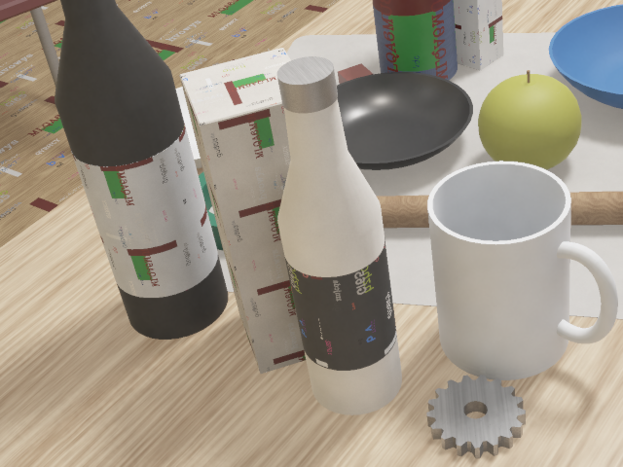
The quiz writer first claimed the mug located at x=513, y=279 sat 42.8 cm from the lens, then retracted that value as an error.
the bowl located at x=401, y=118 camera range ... 90.7 cm
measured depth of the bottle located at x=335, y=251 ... 55.7 cm
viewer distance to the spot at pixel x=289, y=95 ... 51.8 cm
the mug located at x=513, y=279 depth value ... 59.1 cm
